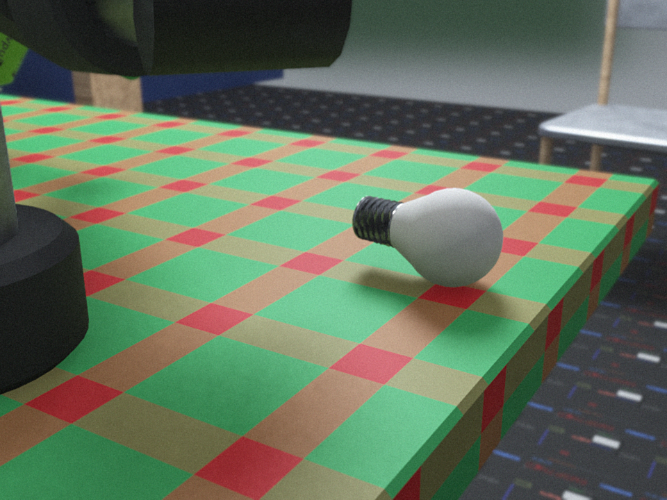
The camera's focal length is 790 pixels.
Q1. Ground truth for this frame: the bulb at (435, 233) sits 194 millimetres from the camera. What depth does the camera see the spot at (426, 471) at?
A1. 140 millimetres

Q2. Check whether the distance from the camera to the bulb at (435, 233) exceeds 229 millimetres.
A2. Nope

